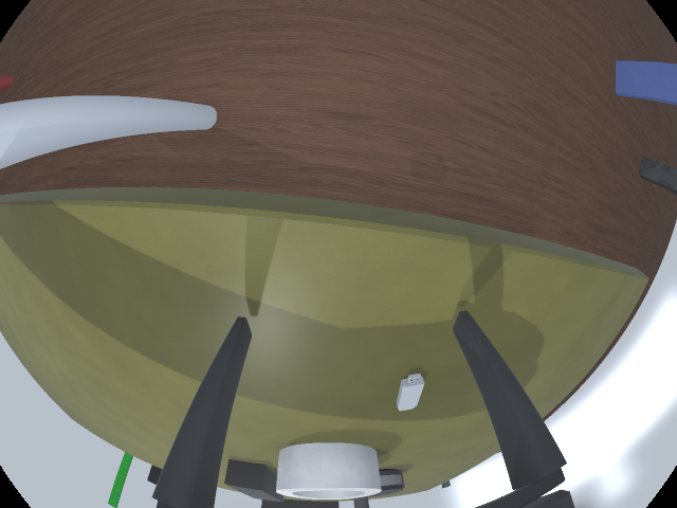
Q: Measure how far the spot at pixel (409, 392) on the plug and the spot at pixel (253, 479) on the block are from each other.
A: 26.8 cm
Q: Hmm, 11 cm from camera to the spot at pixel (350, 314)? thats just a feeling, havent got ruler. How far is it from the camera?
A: 11.1 cm
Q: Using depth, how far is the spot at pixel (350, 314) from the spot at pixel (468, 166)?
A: 93.9 cm
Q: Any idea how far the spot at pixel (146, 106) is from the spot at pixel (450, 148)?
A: 93.6 cm
